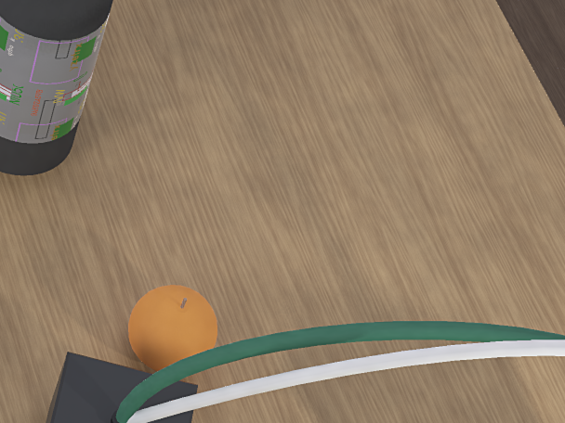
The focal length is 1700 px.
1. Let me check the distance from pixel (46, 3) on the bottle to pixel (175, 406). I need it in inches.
About 11.3 inches, straight-line.
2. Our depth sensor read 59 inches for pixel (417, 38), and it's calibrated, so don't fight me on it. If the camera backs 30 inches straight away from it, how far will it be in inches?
That would be 89 inches.
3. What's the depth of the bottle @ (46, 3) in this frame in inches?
45 inches from the camera.
